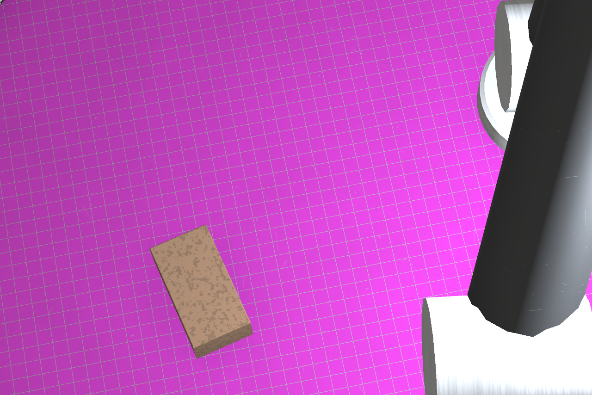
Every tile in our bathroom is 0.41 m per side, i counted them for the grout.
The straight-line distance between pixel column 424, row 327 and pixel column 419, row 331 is 0.32 m.
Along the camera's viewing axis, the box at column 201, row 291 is 1.29 m out.
